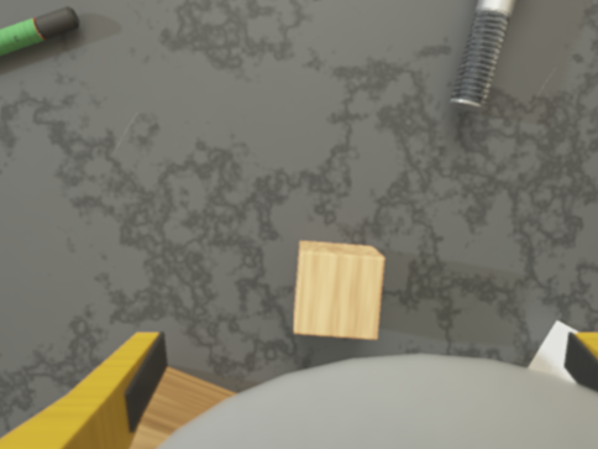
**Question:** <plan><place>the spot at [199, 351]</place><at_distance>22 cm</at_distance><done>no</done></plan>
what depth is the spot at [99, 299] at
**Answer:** 18.7 cm.

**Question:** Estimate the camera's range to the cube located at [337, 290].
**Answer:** 16.1 cm from the camera.

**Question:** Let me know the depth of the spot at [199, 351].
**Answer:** The spot at [199, 351] sits about 18.9 cm away.

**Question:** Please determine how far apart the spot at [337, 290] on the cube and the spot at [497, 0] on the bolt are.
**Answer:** Estimated: 10.7 cm.

